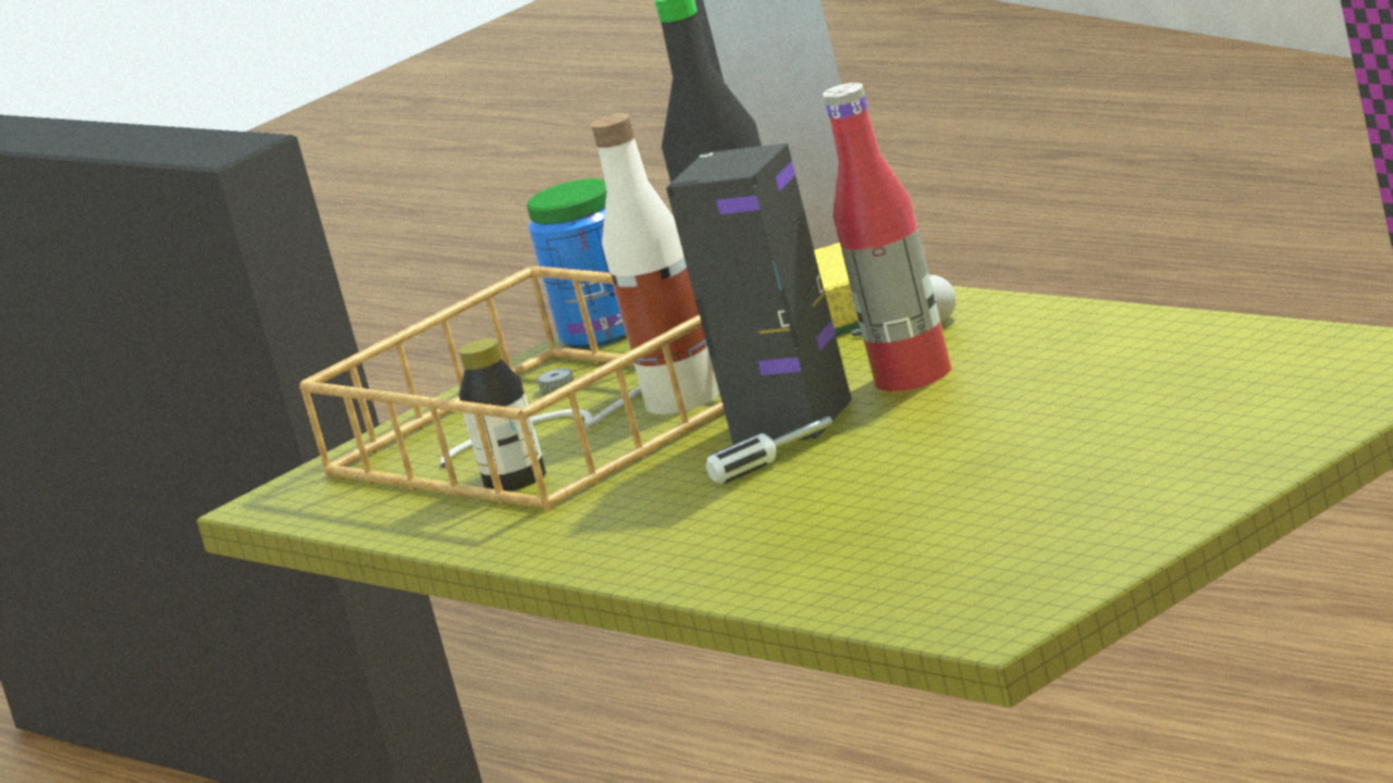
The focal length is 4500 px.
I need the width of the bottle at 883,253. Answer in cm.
about 6 cm

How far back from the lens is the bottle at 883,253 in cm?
about 335 cm

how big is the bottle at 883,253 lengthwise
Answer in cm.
about 24 cm

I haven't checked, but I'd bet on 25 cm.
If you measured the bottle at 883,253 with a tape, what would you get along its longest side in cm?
about 24 cm

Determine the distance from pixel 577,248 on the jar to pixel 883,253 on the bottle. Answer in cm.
about 38 cm

